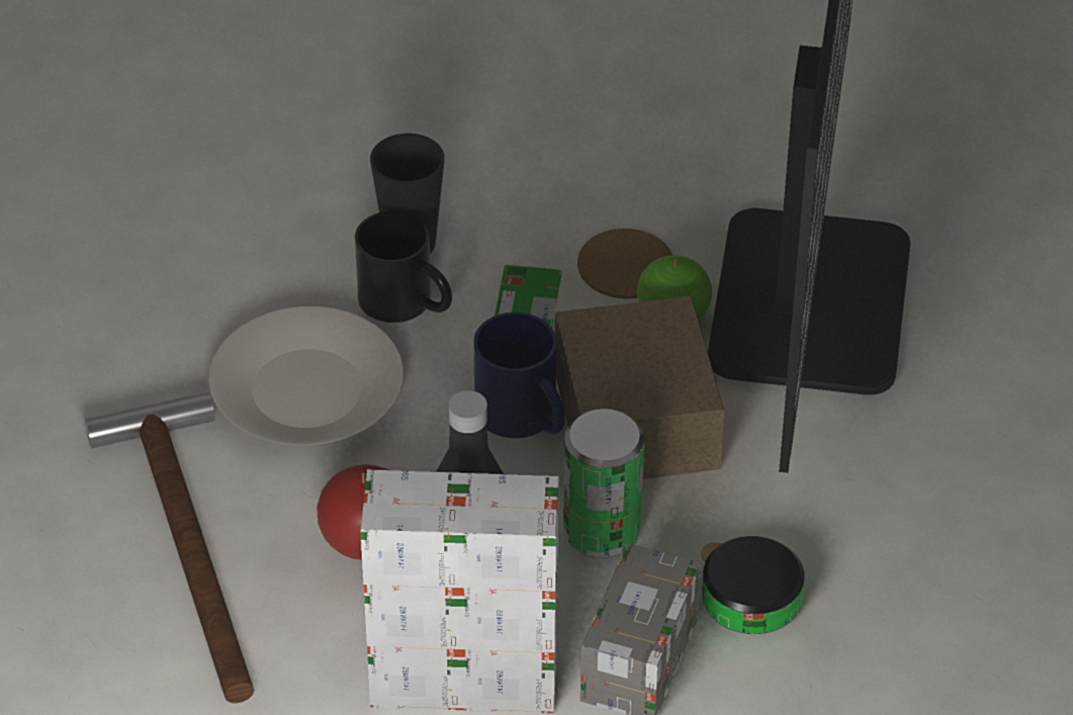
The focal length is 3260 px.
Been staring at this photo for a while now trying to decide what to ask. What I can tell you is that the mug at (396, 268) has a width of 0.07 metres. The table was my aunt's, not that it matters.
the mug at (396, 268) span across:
0.07 metres.
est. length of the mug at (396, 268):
0.1 metres.
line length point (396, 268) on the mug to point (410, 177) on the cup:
0.13 metres.
